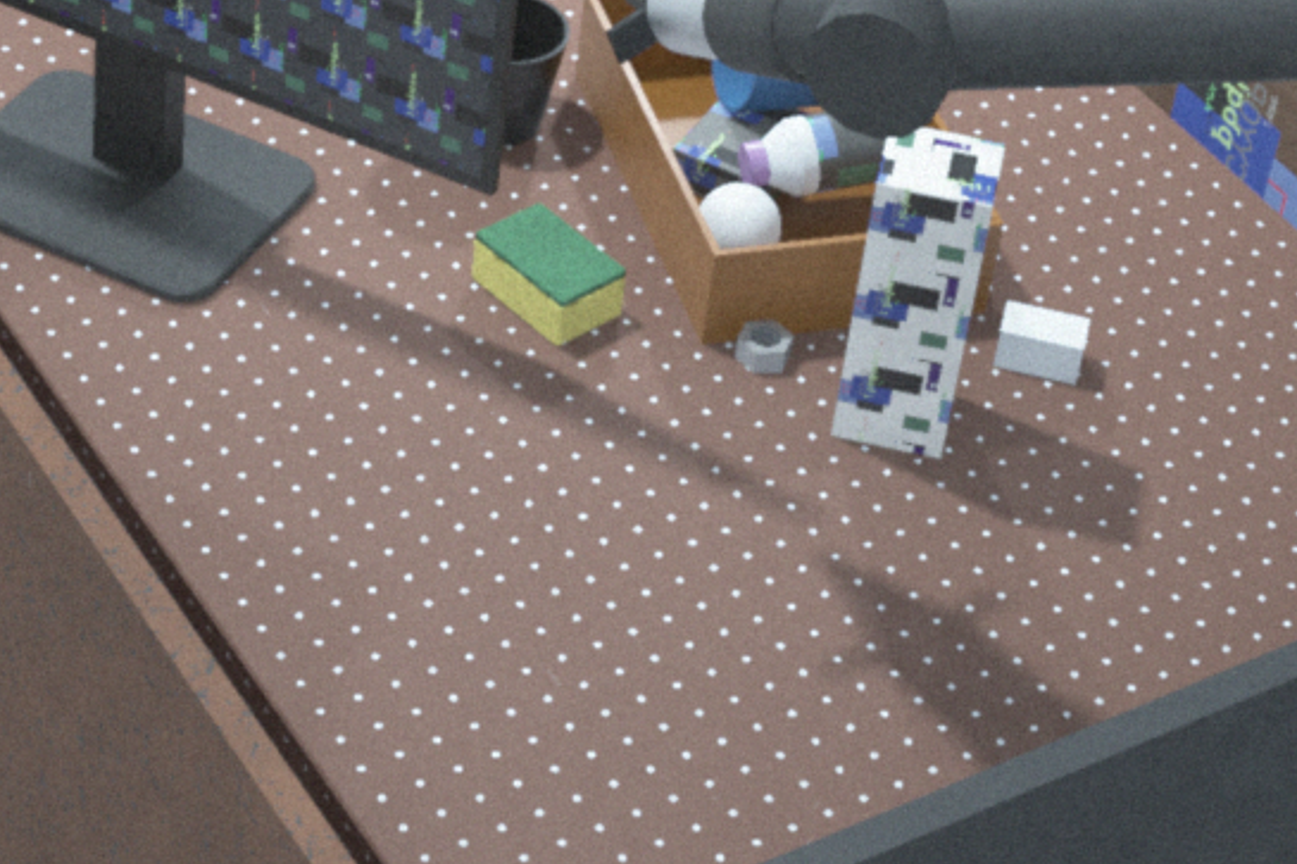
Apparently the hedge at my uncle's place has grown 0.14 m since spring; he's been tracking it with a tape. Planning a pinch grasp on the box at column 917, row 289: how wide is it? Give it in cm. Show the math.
Distance ≈ 217.6 cm
Opposite edges: (860, 279), (972, 301)
Span in the image = √((972 − 860)² + (301 − 279)²) = 114 px
Focal length ≈ 3560 px
Real span = distance × span in the image ÷ focal length = 217.6 × 114 ÷ 3560 = 7.0 cm
